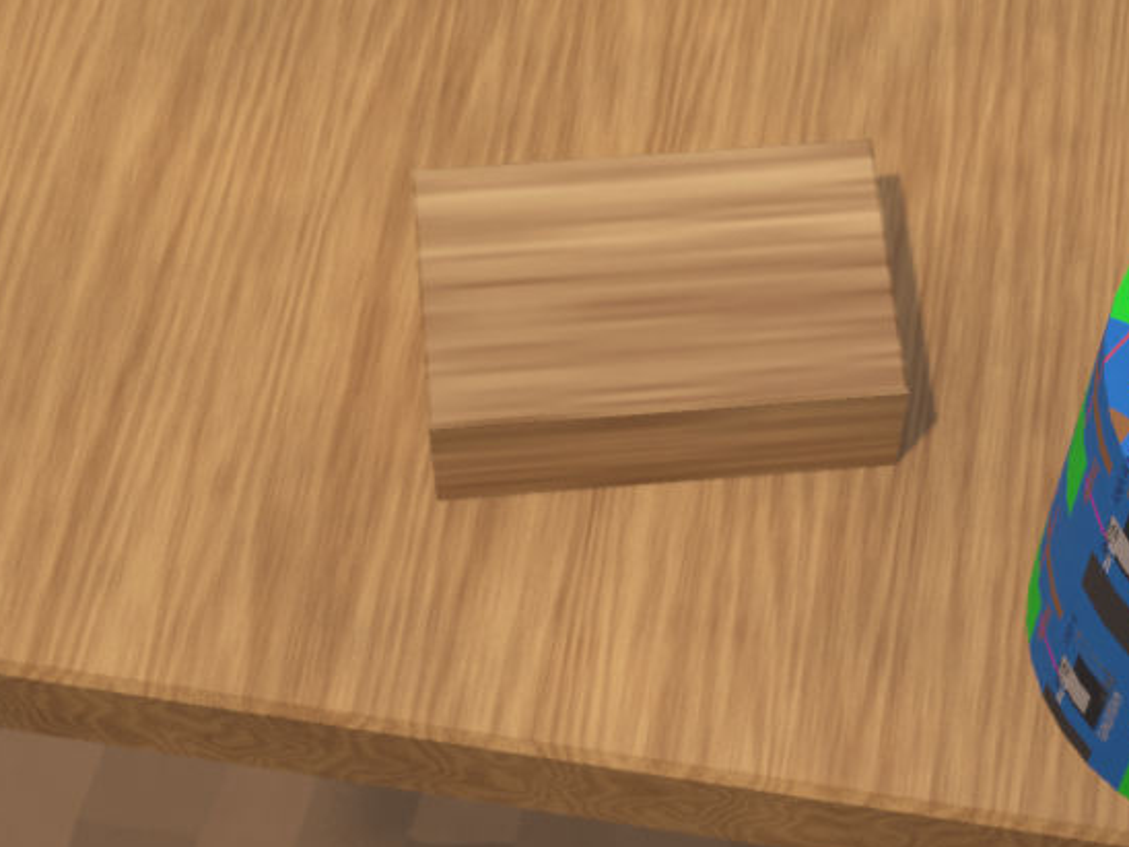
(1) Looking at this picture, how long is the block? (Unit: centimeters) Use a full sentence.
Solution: Along its longest axis, the block measures 7.8 cm.
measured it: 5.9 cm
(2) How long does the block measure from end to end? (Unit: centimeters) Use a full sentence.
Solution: The true length of the block, not its pixel size, is 5.9 cm.
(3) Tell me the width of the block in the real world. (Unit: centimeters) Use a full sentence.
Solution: For the block, the width is 4.2 cm.
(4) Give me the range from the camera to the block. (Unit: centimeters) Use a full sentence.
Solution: The scene depth at the block is 37.2 cm.
